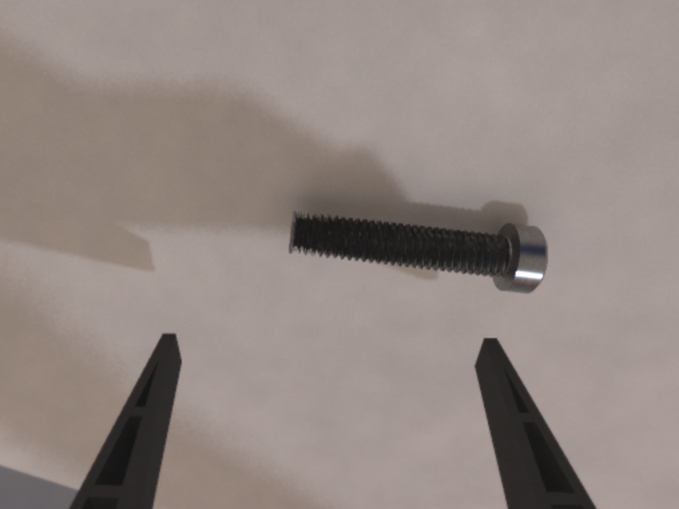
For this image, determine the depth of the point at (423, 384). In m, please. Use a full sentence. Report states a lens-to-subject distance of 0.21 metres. Measured from the camera, the point at (423, 384) is 0.21 metres away.
